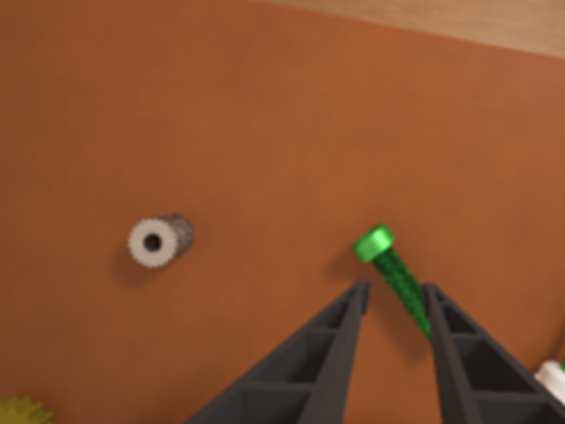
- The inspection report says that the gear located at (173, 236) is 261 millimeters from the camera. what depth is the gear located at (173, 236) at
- 261 millimeters.
